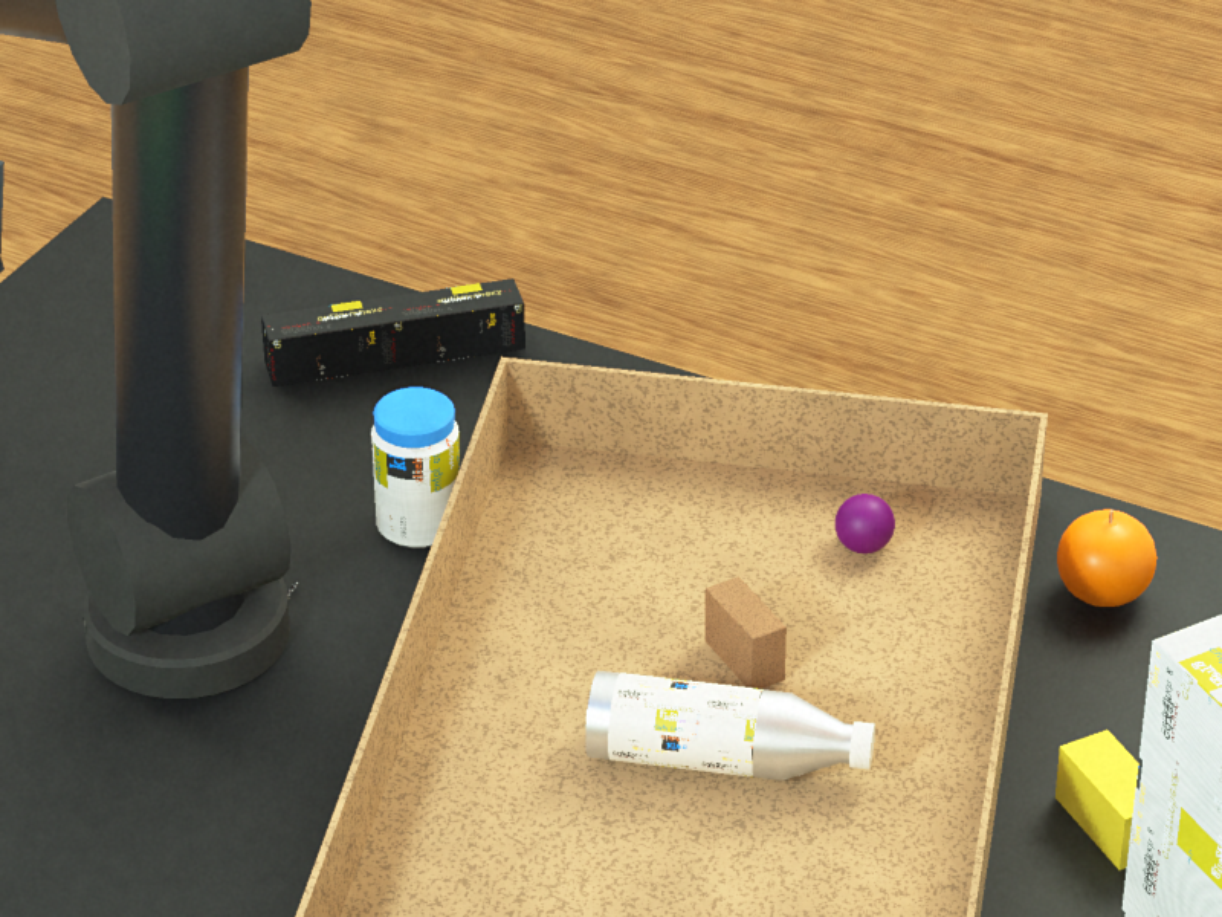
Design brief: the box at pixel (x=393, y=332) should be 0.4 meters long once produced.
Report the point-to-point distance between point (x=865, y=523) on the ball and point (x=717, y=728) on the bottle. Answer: About 0.26 meters
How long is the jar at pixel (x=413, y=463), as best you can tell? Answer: About 0.11 meters
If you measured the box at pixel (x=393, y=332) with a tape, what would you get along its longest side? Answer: About 0.2 meters
